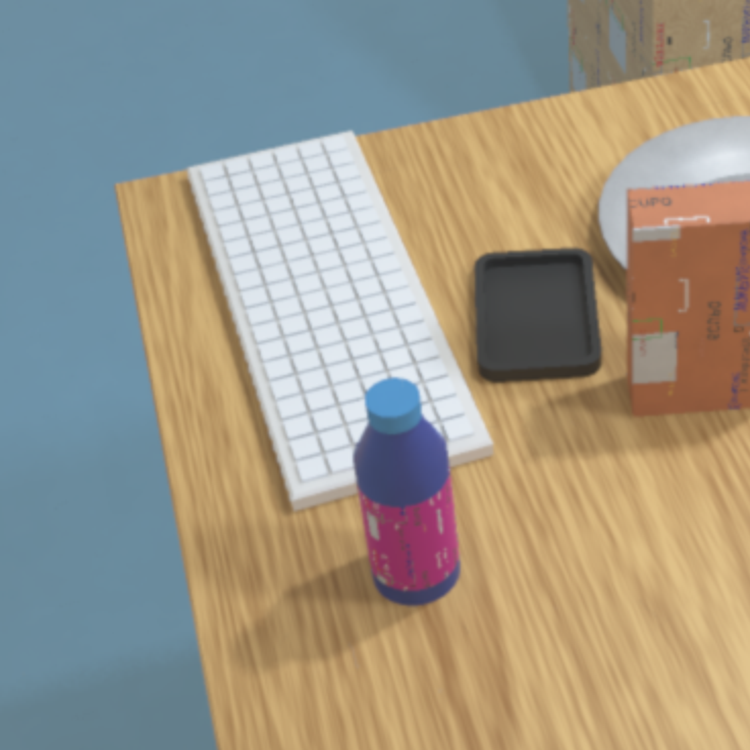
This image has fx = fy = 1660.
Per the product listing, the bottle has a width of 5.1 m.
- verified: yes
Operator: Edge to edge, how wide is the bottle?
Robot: 5.1 m can't be right. It looks like about 5.1 cm.
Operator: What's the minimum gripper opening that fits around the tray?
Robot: 8.3 cm
